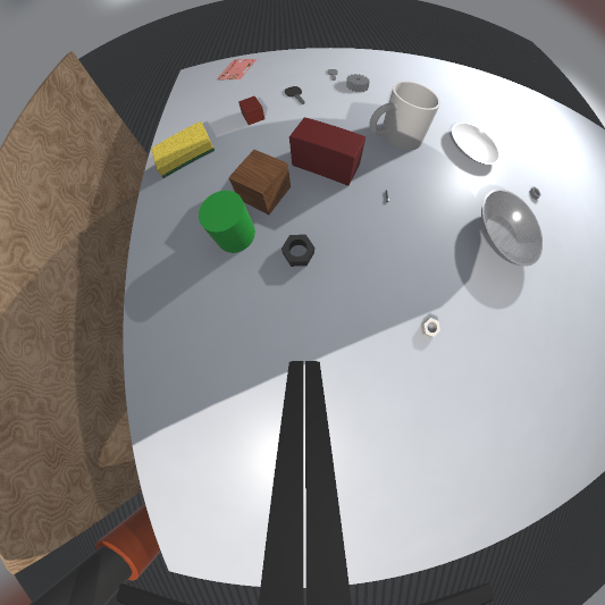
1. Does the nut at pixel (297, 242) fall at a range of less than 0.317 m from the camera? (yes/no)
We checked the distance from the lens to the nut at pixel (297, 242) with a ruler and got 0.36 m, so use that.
no
